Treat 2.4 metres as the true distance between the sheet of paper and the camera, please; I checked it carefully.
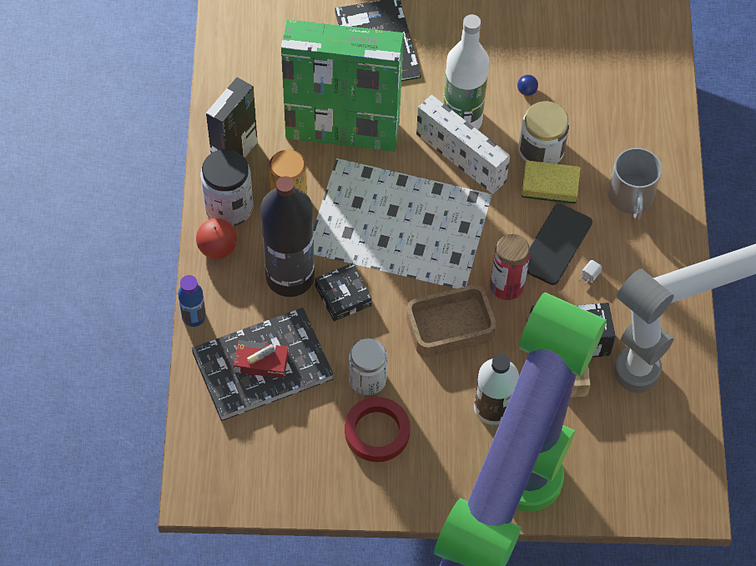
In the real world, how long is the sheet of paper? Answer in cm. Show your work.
Distance from the camera = 240.0 cm (as stated)
Endpoints: (321, 205), (478, 242)
Size in the image = √((478 − 321)² + (242 − 205)²) = 161 px
Focal length ≈ 1840 px
True size = distance from the camera × size in the image ÷ focal length = 240.0 × 161 ÷ 1840 = 21.0 cm
